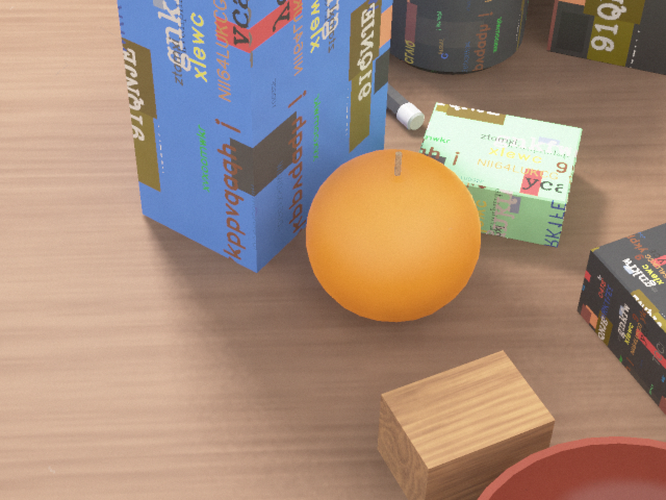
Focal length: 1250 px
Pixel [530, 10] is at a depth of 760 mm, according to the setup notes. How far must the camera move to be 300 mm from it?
460 mm
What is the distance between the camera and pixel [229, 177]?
563 mm
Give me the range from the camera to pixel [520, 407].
494 mm
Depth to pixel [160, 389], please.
543 mm
